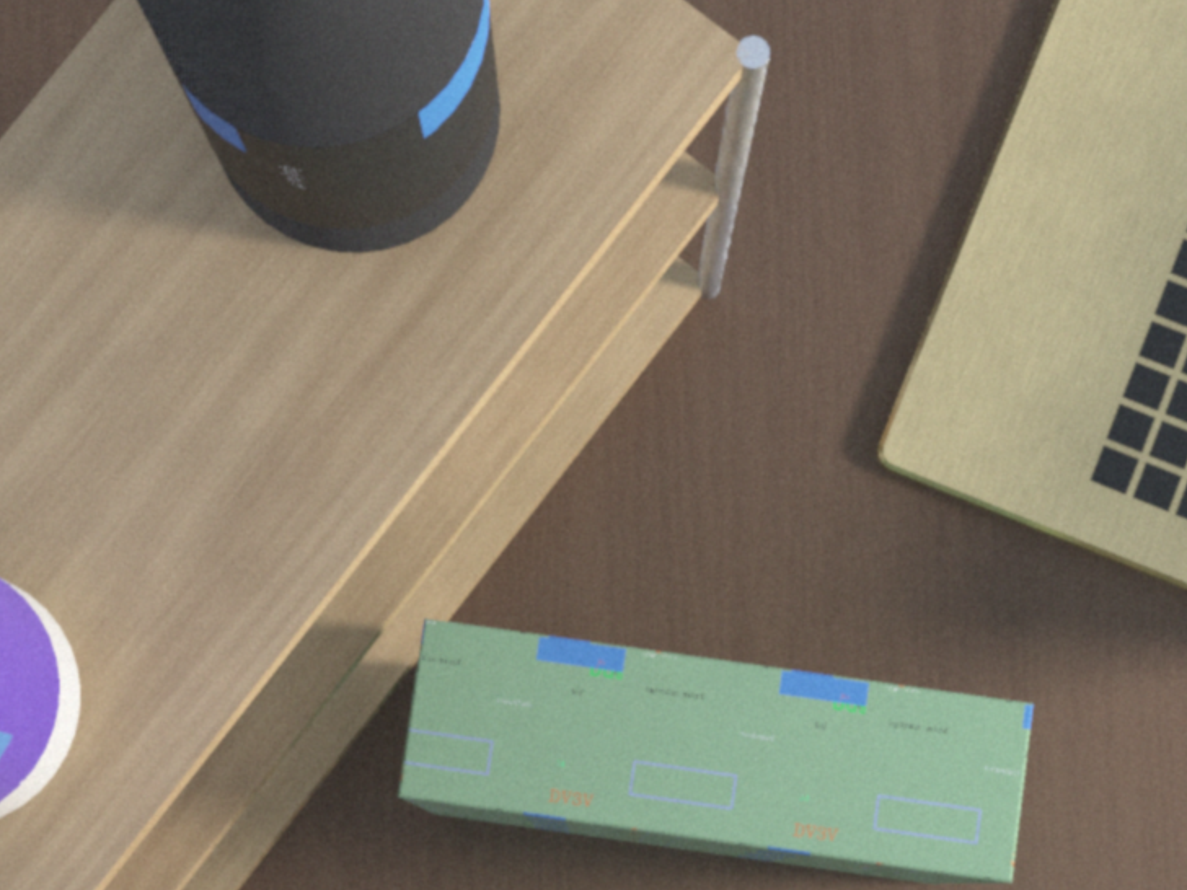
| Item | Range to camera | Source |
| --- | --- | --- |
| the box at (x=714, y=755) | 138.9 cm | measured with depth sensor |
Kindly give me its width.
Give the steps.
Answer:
Depth ~ 138.9 cm (as stated)
Edge pixels: (703, 851), (729, 663)
Size in the image = sqrt((729 - 703)**2 + (851 - 663)**2) = 190 px
Focal length ~ 3530 px
Actual size = depth * size in the image / focal length = 138.9 * 190 / 3530 = 7.5 cm
